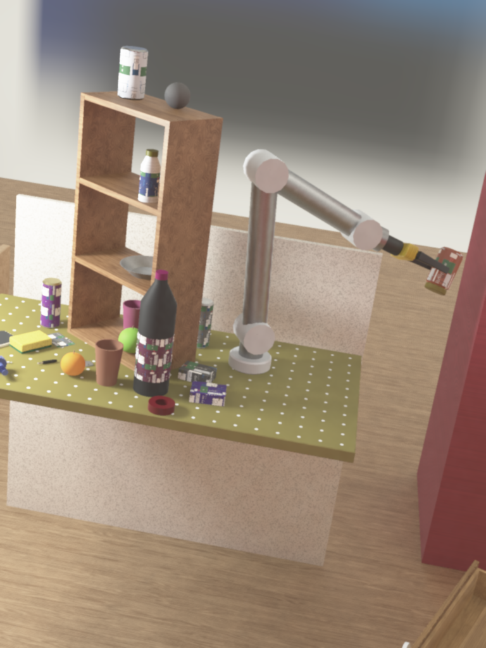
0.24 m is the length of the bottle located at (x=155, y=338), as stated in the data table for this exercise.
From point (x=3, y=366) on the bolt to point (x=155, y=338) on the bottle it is 0.29 m.
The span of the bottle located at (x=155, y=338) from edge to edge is 0.06 m.
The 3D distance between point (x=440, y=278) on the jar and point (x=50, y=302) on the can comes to 0.8 m.
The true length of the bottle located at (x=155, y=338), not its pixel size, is 0.24 m.
